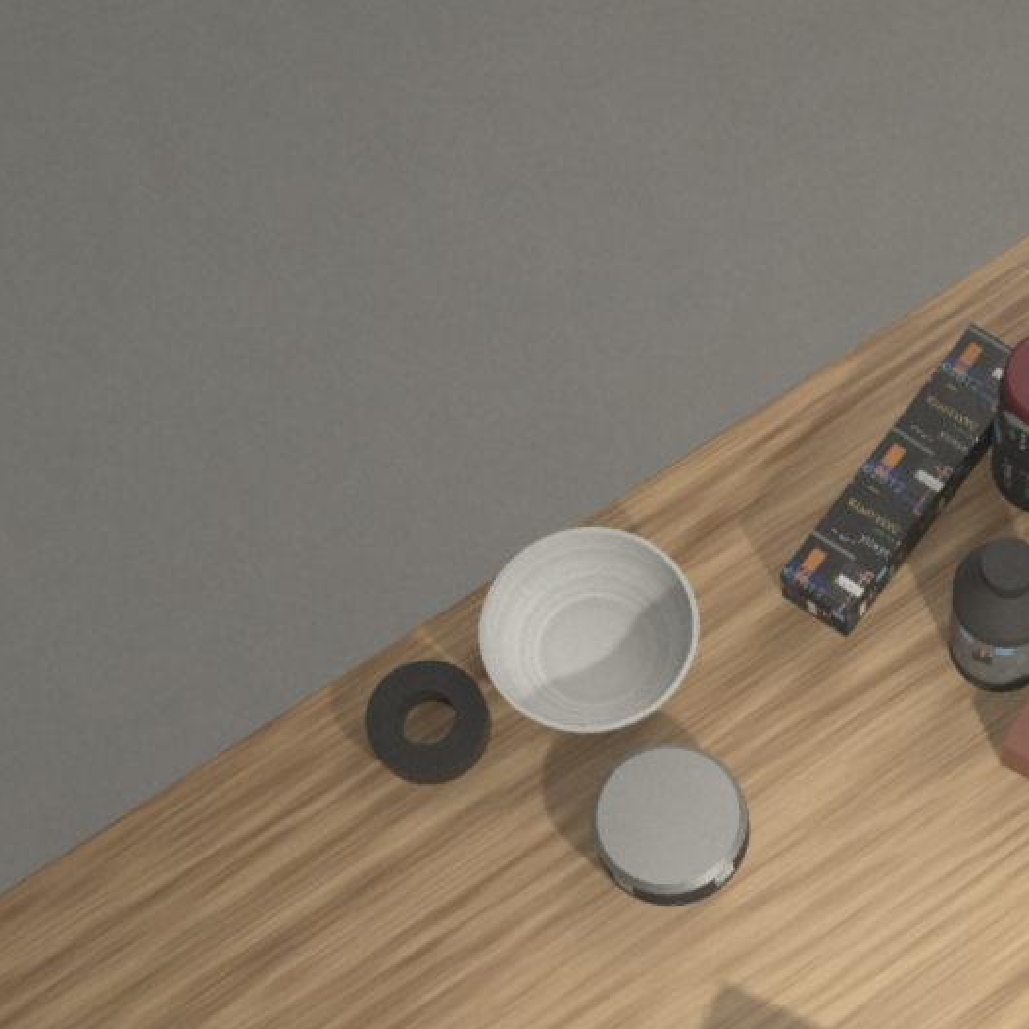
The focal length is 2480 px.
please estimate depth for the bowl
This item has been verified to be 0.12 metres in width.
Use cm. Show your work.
Actual span = 12.0 cm (as stated)
Endpoints: (481, 630), (696, 630)
Span in pixels = 696 - 481 = 215 px
Depth = focal length * actual span / span in pixels = 2480 * 12.0 / 215 = 138.4 cm
